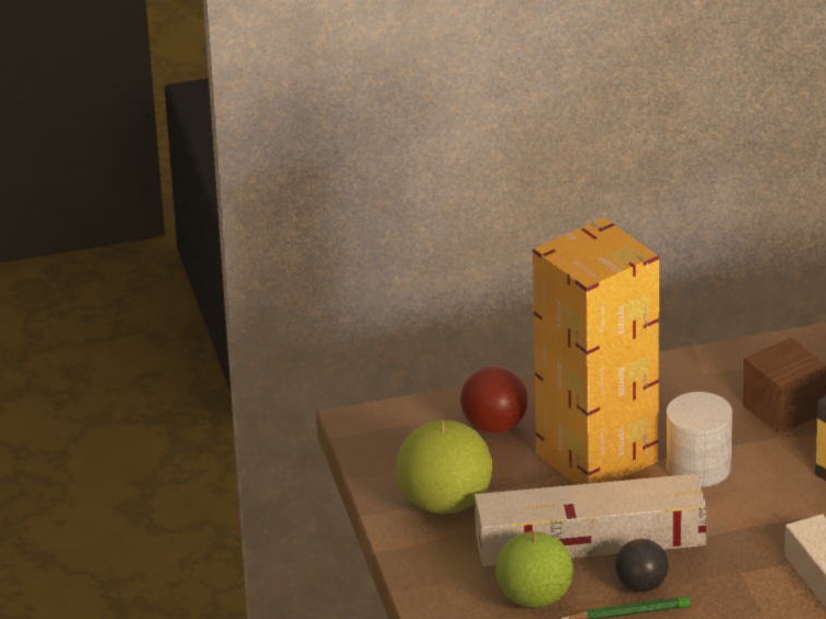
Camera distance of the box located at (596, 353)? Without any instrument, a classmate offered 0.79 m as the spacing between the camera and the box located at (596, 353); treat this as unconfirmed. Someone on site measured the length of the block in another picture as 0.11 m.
3.41 m
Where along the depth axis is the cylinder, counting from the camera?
3.47 m
